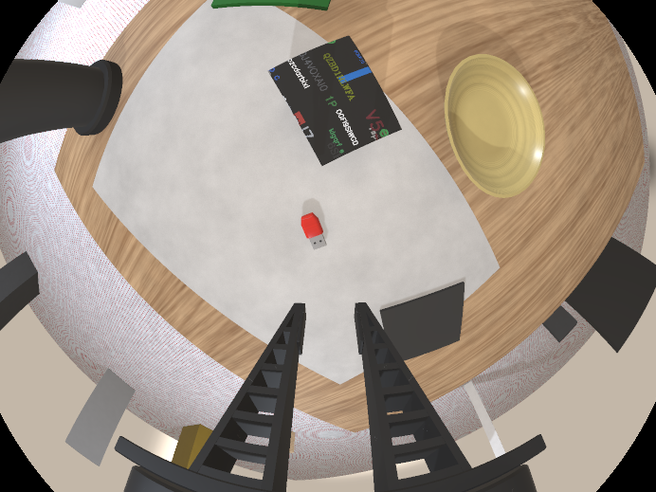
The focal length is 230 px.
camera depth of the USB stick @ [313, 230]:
18.9 cm.
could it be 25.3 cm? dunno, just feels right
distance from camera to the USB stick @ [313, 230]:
18.9 cm.
